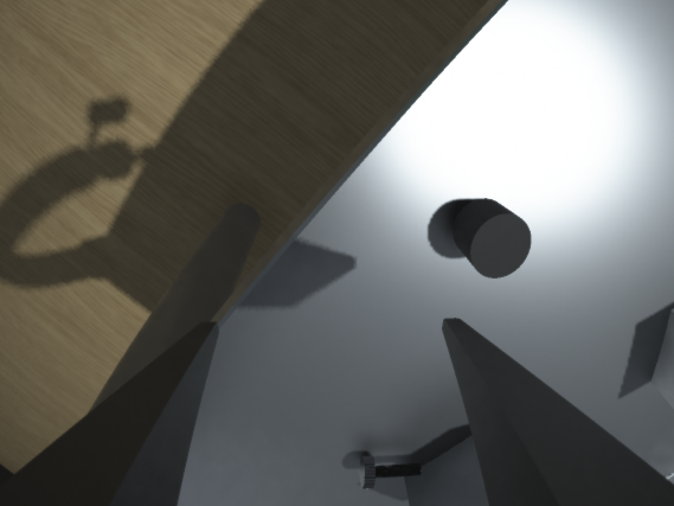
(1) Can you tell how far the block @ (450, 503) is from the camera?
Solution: 0.2 m
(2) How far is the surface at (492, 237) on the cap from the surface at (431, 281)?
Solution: 0.043 m
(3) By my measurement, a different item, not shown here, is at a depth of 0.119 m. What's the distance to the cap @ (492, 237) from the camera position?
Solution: 0.143 m
